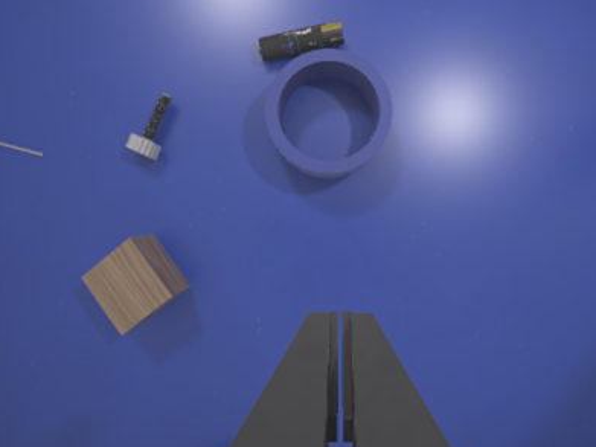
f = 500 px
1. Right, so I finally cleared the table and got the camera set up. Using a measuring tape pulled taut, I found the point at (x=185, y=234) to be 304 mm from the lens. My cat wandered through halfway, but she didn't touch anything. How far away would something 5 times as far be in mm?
1520 mm
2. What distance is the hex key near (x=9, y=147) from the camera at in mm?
about 307 mm
